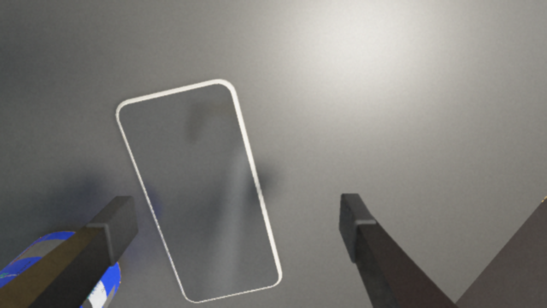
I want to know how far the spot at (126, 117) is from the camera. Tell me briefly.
0.201 m, roughly.
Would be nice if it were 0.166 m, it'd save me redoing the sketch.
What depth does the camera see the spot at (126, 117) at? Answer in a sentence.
It's roughly 0.201 m from the lens.
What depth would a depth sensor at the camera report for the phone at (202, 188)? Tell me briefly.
Approximately 0.217 m.
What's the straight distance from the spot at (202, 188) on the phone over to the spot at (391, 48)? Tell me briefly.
Somewhere around 0.148 m.
